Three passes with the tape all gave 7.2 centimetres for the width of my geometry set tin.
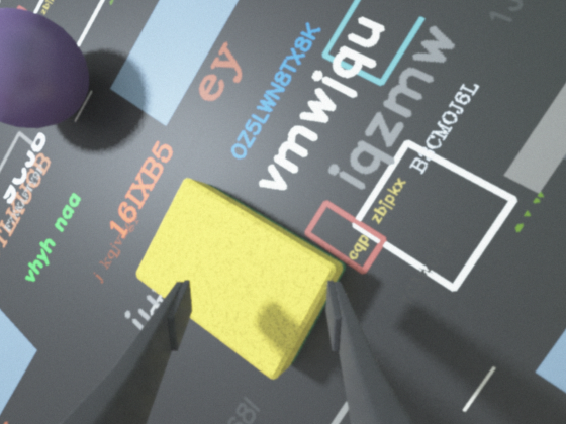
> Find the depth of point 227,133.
Looks like 22.4 centimetres.
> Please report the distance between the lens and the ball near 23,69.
Somewhere near 20.8 centimetres.
